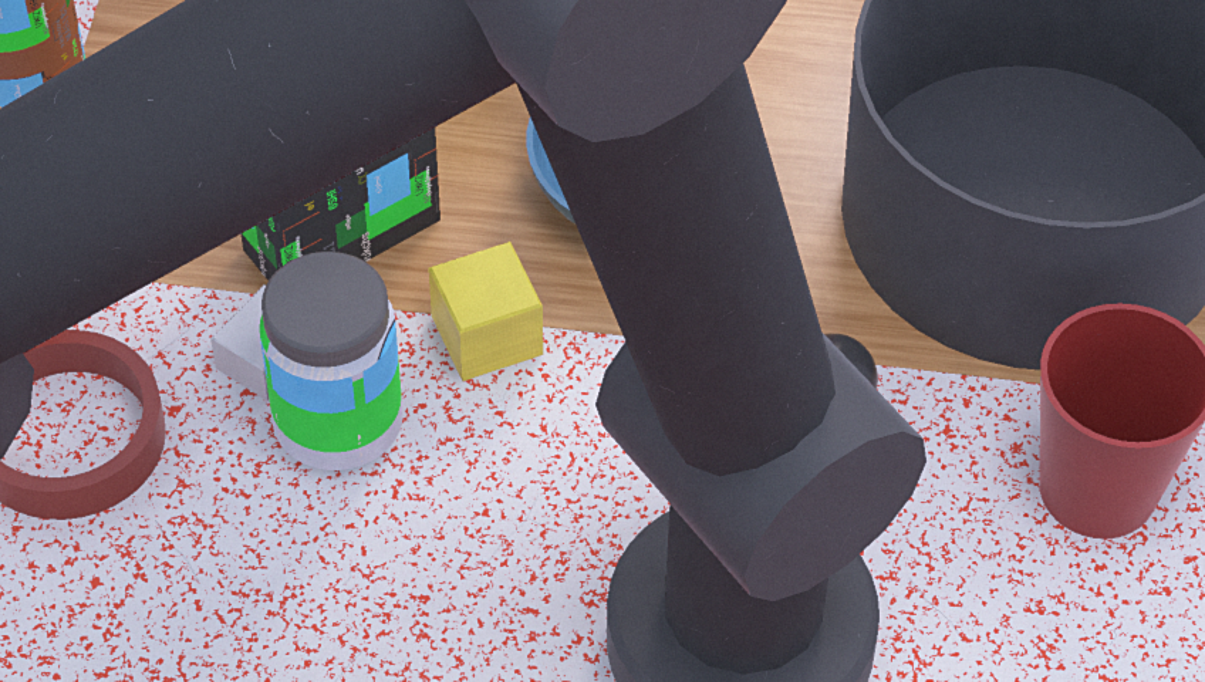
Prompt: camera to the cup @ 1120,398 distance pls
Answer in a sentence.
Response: I'd say 134 centimeters.

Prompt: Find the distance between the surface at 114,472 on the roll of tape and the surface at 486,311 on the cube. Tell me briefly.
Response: approx 19 centimeters

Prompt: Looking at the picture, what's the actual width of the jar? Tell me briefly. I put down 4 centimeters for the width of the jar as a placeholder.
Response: Approximately 6 centimeters.

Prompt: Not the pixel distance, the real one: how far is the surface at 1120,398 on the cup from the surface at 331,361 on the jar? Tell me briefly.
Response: Looks like 36 centimeters.

